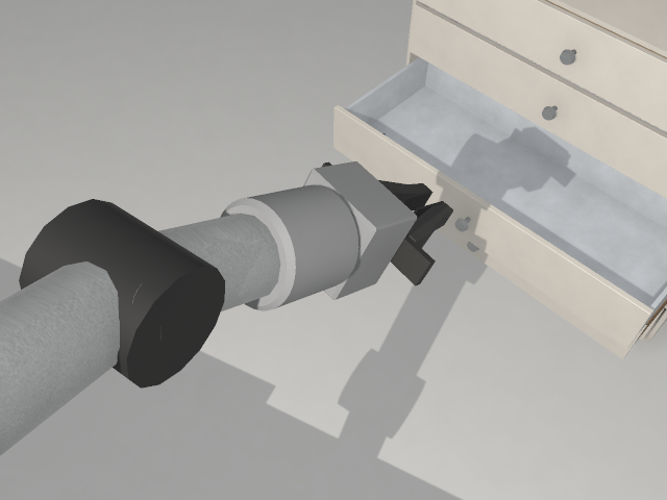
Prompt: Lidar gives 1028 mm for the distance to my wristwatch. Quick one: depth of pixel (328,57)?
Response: 2199 mm

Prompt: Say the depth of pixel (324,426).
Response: 1452 mm

